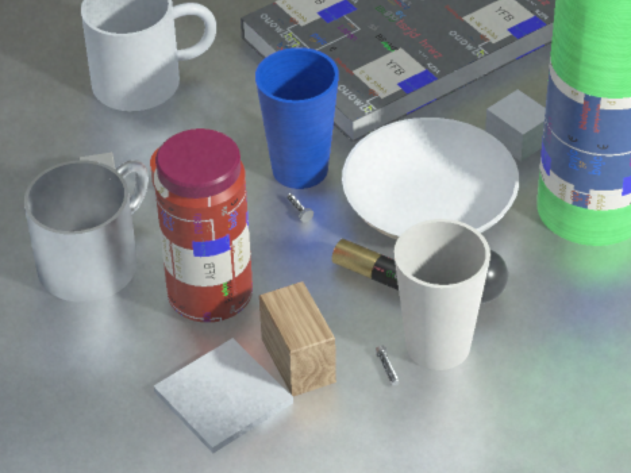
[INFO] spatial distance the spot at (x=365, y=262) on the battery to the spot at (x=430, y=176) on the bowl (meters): 0.12
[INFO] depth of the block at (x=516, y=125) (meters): 1.52
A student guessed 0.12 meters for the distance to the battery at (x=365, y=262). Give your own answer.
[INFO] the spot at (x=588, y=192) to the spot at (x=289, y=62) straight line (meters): 0.26
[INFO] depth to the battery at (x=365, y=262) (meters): 1.43
